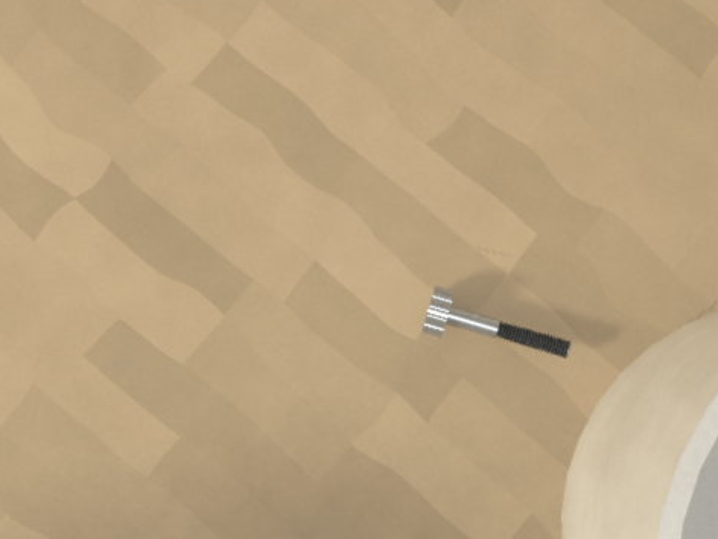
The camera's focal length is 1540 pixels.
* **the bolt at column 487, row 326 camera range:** 30.3 centimetres.
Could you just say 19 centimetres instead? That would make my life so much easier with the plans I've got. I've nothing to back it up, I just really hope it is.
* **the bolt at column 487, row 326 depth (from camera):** 30.3 centimetres.
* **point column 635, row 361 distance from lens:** 30.7 centimetres.
